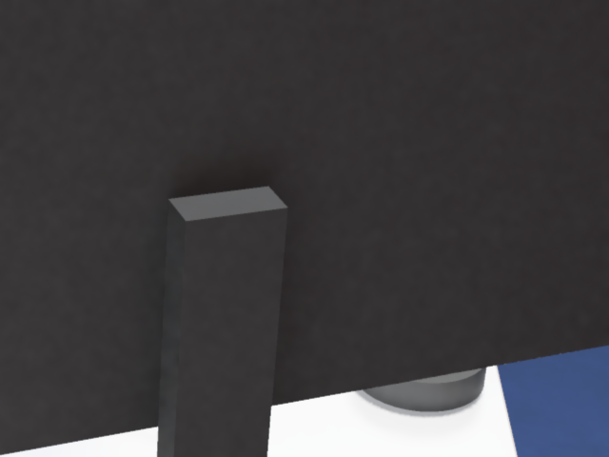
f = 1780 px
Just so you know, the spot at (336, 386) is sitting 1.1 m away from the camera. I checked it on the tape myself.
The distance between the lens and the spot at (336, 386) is 1.1 m.
